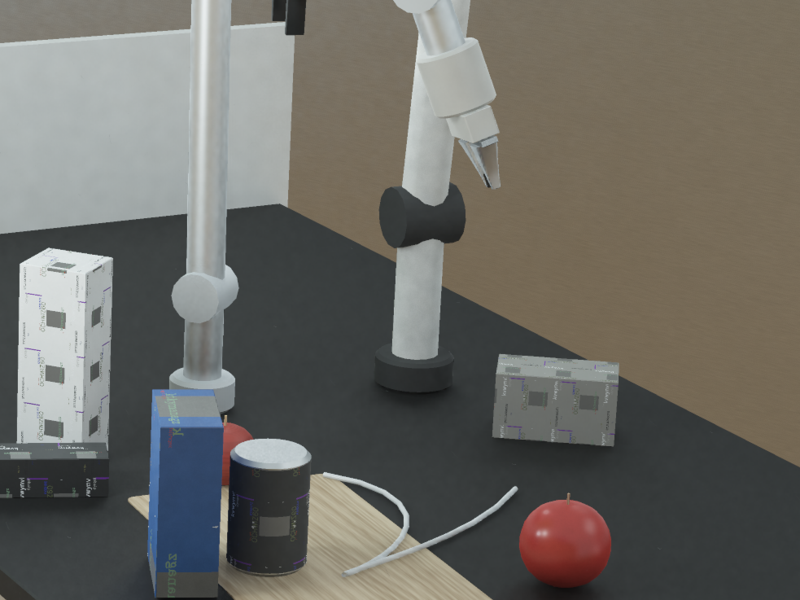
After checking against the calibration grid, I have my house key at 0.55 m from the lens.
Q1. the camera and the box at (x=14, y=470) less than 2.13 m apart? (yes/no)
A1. no

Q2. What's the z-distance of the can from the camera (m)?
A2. approximately 2.73 m

